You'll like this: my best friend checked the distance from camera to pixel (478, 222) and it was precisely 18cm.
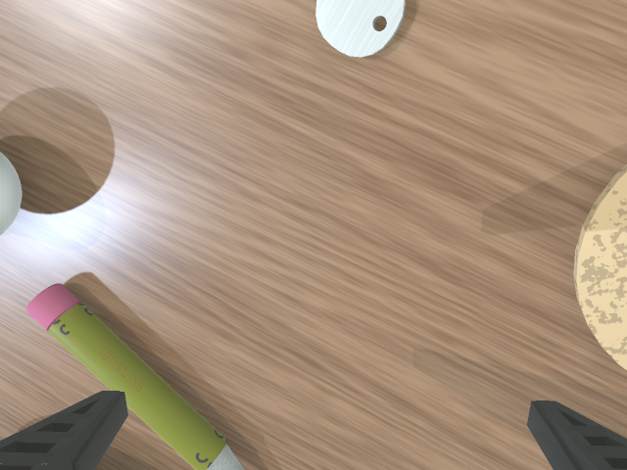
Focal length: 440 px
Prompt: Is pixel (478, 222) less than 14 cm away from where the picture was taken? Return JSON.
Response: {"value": false}

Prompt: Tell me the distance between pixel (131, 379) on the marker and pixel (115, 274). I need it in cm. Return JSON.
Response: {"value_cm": 6}

